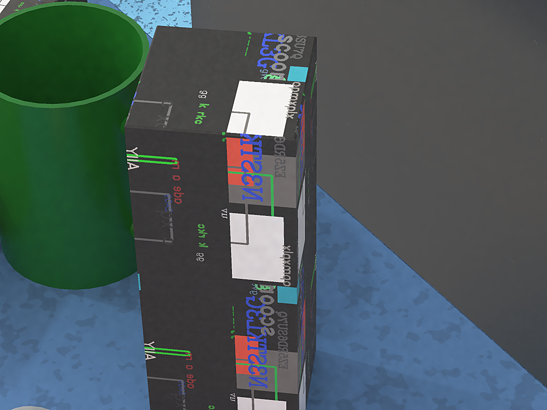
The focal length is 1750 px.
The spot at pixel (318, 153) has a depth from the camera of 114.2 cm.
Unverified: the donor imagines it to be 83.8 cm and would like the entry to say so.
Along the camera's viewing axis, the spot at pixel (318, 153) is 114.2 cm out.
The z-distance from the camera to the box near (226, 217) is 69.3 cm.
